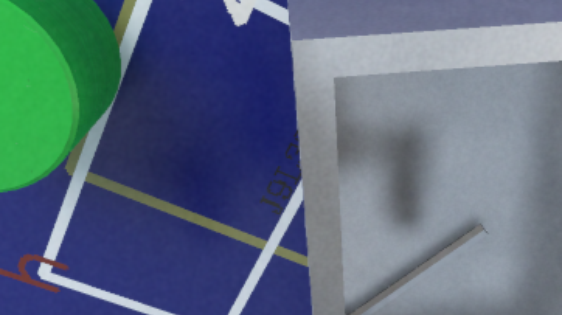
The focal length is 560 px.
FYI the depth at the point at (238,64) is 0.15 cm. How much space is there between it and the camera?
About 0.154 meters, going by the photo. Is 0.15 cm a typo?
